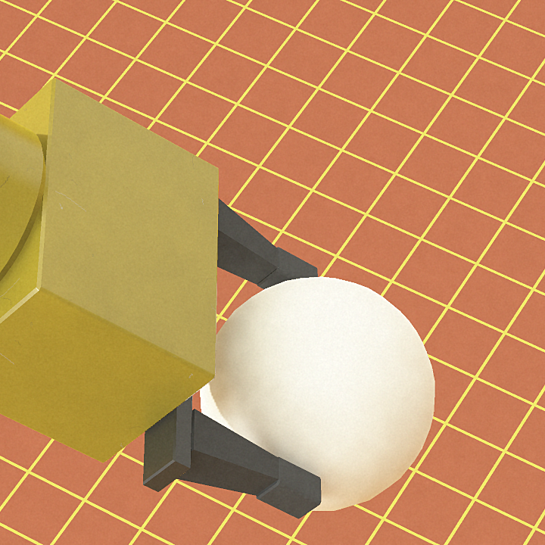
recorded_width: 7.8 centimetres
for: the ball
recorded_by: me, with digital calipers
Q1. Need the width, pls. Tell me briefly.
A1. 7.8 centimetres wide.

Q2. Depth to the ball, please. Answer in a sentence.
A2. The camera is 86.8 centimetres from the ball.

